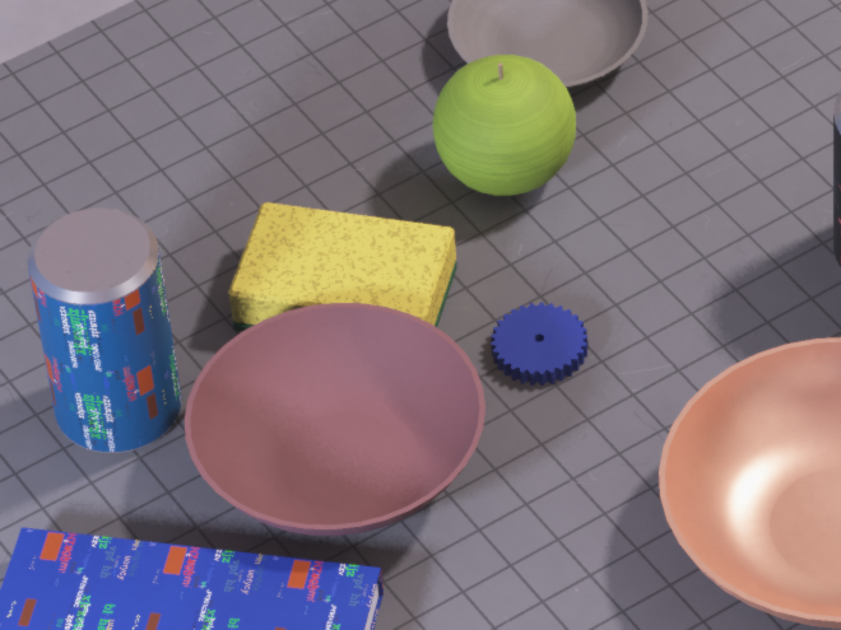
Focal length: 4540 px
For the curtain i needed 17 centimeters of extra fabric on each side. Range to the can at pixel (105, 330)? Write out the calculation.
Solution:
Real span ~ 6.5 cm
Edge pixels: (41, 340), (169, 320)
Span in pixels = sqrt((169 - 41)**2 + (340 - 320)**2) = 130 px
Depth = focal length * real span / span in pixels = 4540 * 6.5 / 130 = 227.0 cm
